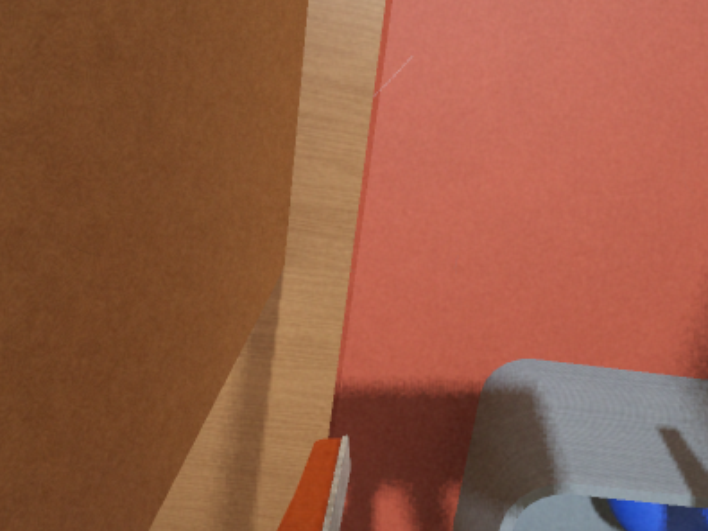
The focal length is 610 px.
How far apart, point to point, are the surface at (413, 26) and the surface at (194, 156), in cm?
44 cm
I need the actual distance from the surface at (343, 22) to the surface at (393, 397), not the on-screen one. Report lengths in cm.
92 cm
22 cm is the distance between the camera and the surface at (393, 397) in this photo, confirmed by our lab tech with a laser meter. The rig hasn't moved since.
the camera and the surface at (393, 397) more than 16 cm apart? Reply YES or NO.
YES
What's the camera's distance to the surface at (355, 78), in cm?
104 cm
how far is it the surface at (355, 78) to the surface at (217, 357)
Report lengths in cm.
53 cm
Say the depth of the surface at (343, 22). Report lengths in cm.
101 cm
